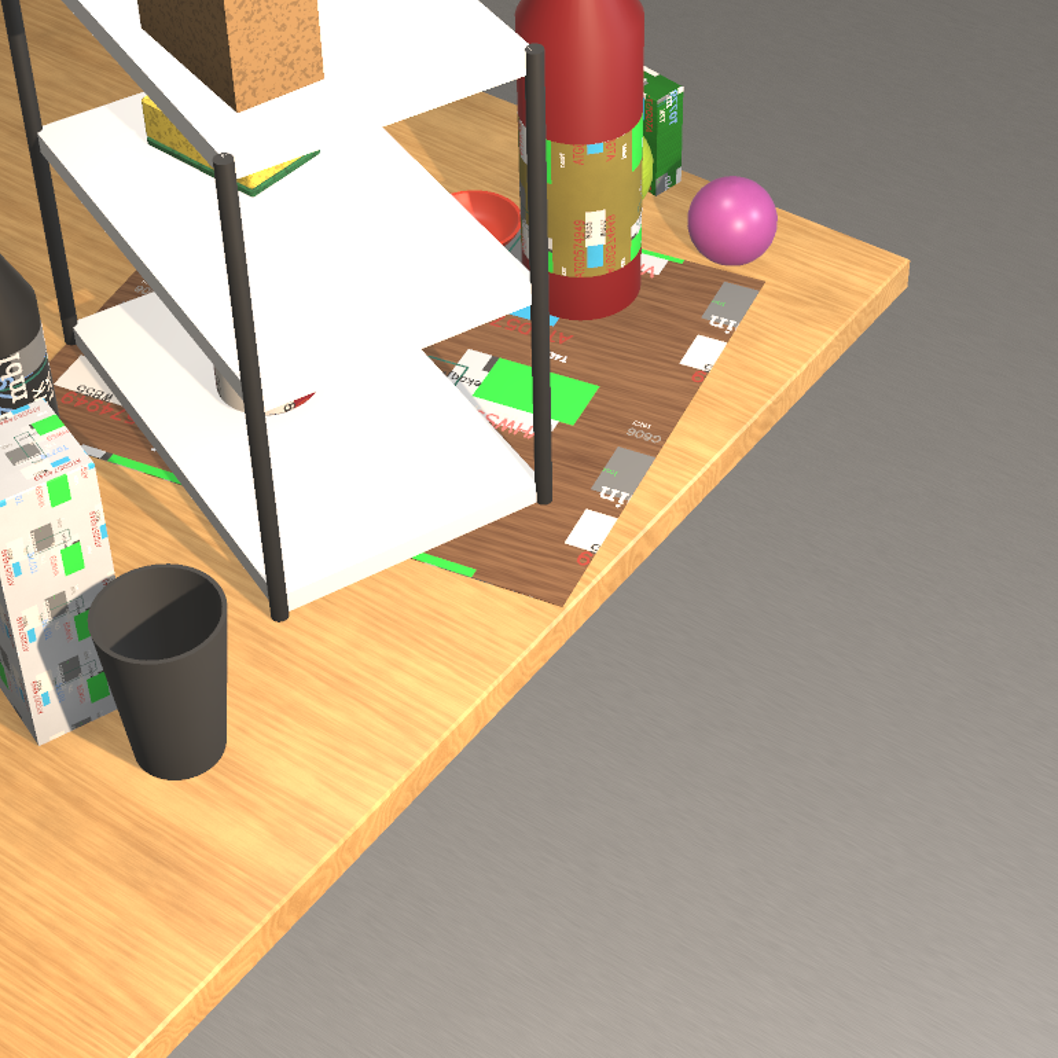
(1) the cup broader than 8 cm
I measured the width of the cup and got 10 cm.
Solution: Yes.
